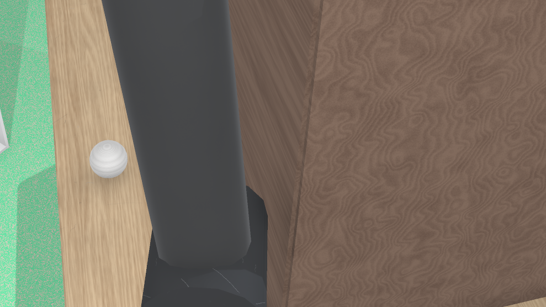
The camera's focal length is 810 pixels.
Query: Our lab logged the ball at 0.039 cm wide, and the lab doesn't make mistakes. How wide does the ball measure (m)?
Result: Roughly 0.039 m. The 0.039 cm figure must have the wrong number or unit.
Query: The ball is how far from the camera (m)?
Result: Its depth is about 0.832 m.
